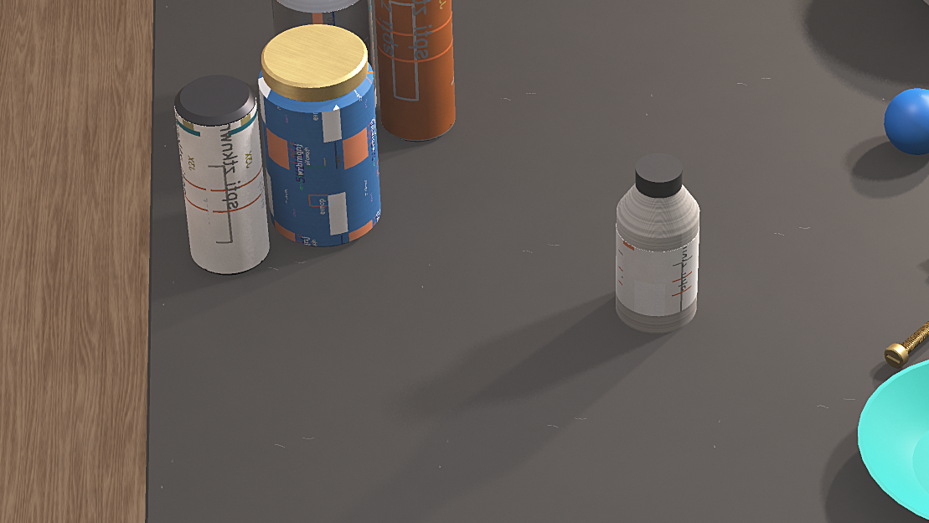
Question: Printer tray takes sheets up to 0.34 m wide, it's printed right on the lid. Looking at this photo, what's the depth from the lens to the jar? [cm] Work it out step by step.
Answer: True span ≈ 15.2 cm
Opposite edges: (312, 24), (325, 247)
Span in pixels = √((325 - 312)² + (247 - 24)²) = 223 px
Focal length ≈ 2860 px
Depth = focal length × true span / span in pixels = 2860 × 15.2 / 223 = 194.9 cm
